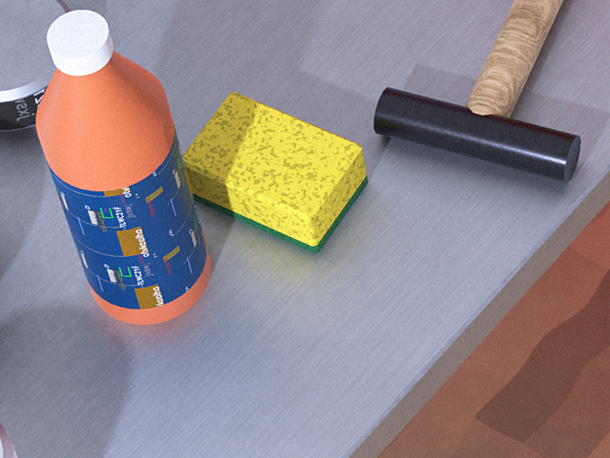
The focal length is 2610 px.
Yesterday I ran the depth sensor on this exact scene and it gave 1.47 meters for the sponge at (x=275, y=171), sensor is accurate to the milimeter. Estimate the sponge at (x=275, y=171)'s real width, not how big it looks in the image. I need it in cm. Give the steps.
Depth: about 147.0 cm (as stated)
Edges: (250, 224), (297, 119)
Apparent span = sqrt((297 - 250)^2 + (224 - 119)^2) = 115 px
Physical span = depth * apparent span / focal length = 147.0 * 115 / 2610 = 6.5 cm
